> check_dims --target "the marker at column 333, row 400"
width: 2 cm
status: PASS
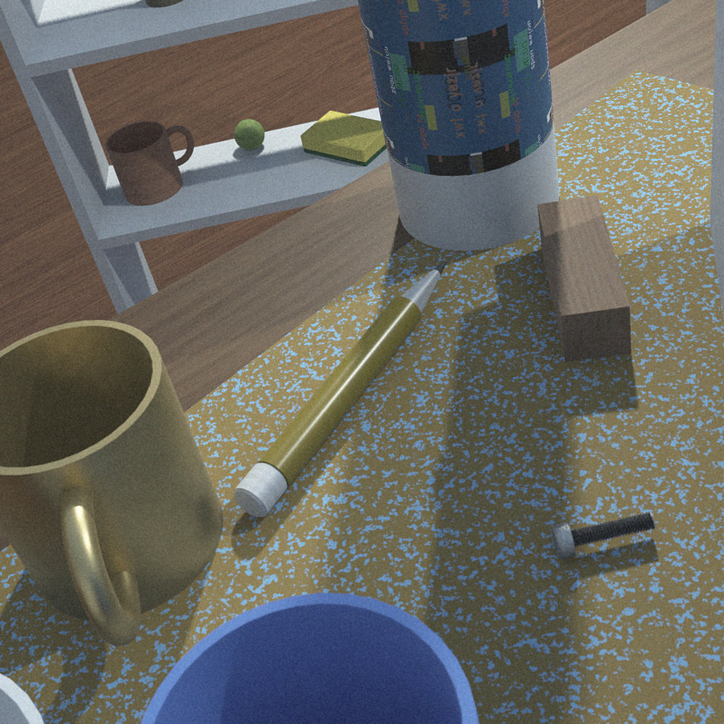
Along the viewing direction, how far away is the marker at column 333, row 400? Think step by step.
Real size = 2.0 cm (your figure)
Edge pixels: (330, 374), (359, 397)
Size in pixels = sqrt((359 - 330)**2 + (397 - 374)**2) = 37 px
Focal length ~ 1100 px
Depth = focal length * real size / size in pixels = 1100 * 2.0 / 37 = 59.5 cm
